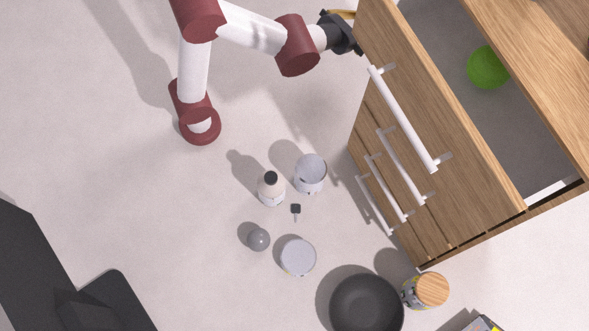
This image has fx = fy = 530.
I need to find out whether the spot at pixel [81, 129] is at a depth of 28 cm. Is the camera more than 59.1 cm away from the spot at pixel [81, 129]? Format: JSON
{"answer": true}

